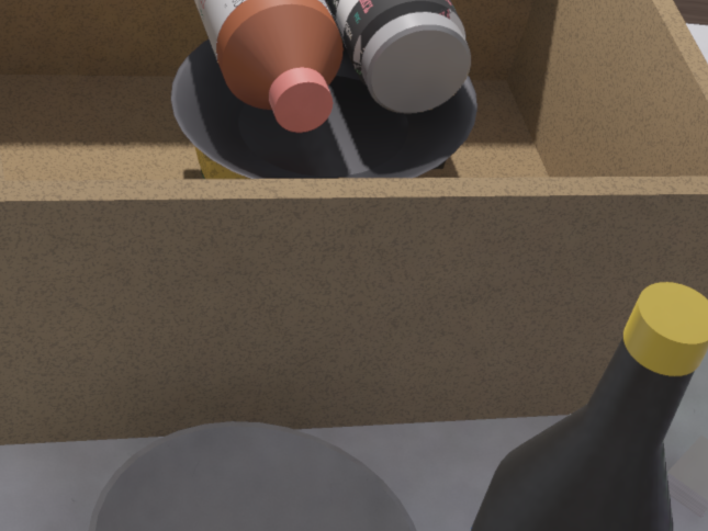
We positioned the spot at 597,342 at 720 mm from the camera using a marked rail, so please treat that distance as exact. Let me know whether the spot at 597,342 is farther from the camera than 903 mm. no
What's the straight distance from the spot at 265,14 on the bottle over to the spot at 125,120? 158 mm
